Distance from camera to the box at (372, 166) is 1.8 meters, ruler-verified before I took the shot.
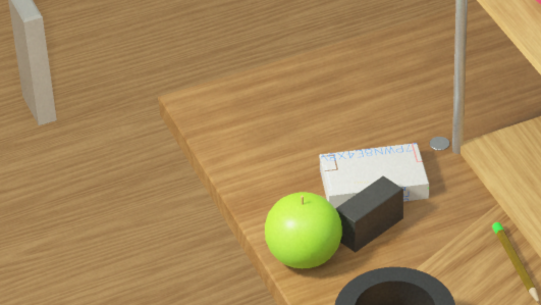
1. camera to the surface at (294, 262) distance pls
1.71 meters
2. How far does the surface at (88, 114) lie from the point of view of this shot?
2.91 meters
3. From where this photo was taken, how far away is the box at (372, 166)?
1.8 meters
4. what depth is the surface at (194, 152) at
1.85 meters
